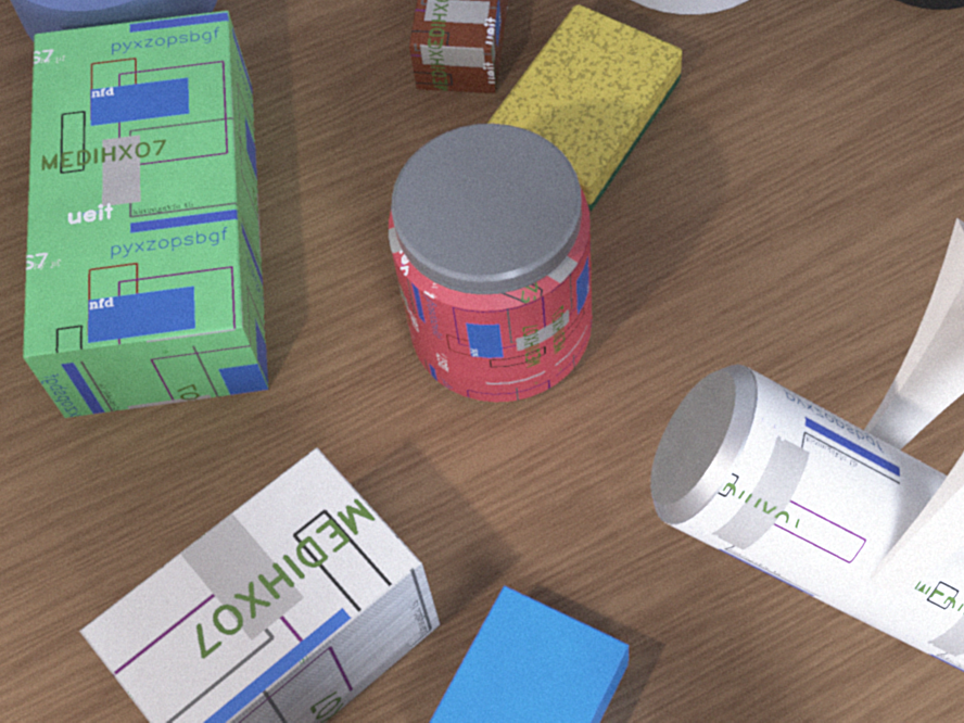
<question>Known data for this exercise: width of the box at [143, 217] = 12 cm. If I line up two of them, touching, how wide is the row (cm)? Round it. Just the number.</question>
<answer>24</answer>
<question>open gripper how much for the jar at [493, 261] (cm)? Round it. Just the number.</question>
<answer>10</answer>
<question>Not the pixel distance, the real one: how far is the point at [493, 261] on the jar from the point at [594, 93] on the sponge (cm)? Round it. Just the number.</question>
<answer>21</answer>
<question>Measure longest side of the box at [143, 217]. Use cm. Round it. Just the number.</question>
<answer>22</answer>
